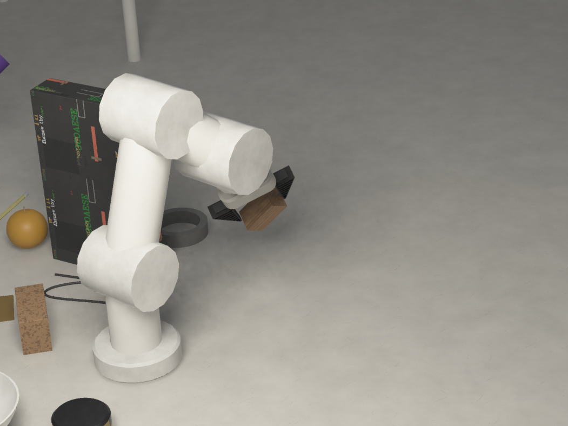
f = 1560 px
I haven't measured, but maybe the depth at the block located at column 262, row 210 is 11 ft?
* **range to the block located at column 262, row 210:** 8 ft
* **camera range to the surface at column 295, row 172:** 10 ft
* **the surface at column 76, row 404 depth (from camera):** 7 ft
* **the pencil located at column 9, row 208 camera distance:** 9 ft
